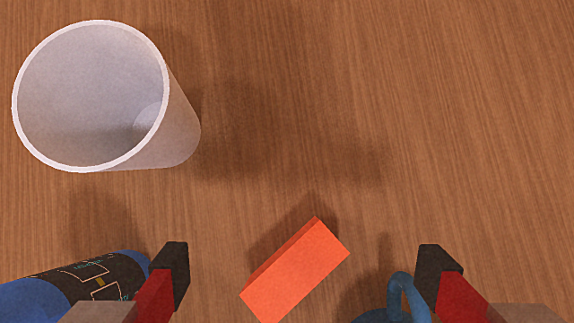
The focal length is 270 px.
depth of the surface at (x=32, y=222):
22.6 cm
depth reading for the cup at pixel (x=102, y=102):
19.9 cm
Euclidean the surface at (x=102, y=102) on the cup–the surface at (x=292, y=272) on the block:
18.1 cm
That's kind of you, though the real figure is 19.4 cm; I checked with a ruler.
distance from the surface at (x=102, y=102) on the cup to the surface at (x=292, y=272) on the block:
19.4 cm
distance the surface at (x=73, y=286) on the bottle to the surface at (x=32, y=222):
13.6 cm
